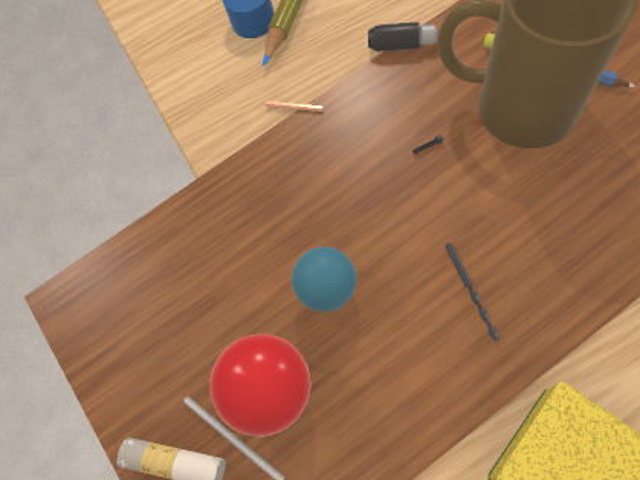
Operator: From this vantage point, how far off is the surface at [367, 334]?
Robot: ~37.1 cm
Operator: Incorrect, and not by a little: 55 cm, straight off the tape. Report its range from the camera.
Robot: 55 cm
